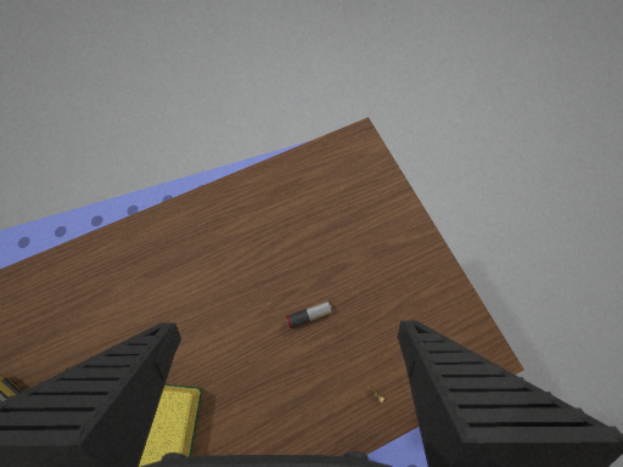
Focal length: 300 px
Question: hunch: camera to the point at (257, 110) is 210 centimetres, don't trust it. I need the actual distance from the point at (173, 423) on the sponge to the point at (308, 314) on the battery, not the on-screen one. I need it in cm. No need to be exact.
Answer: Estimated: 17 centimetres.

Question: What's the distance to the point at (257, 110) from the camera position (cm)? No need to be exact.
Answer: Roughly 151 centimetres from the viewpoint.

